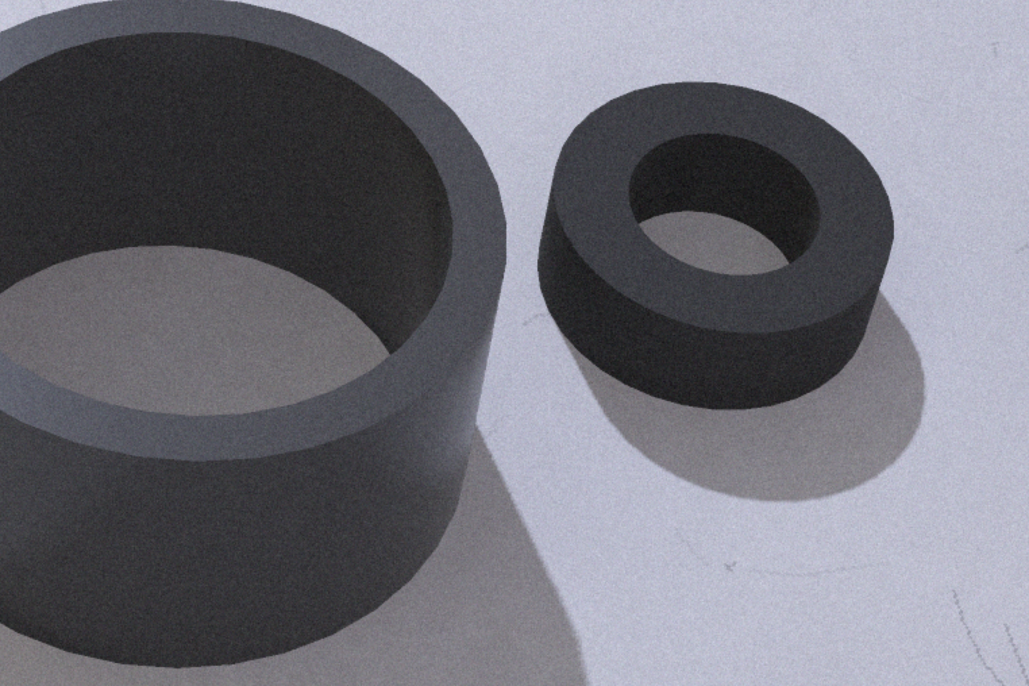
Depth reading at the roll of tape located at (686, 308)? 49.8 cm
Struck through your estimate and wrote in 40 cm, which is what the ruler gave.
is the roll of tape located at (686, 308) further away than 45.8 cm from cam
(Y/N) N
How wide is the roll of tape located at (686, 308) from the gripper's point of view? 4.4 cm
